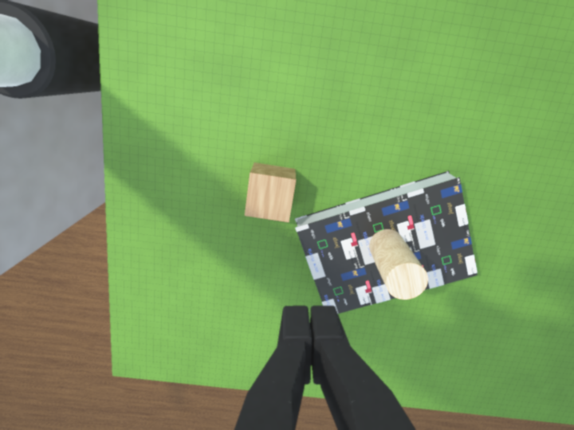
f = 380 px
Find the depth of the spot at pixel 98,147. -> Around 107.4 cm.
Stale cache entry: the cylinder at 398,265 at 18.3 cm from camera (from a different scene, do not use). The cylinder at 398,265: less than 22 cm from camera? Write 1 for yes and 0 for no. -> 0
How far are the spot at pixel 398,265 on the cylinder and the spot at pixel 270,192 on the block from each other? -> 14.4 cm
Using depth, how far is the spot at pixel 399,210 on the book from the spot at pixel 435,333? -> Around 20.3 cm.
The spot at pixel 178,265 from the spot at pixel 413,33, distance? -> Looks like 37.2 cm.
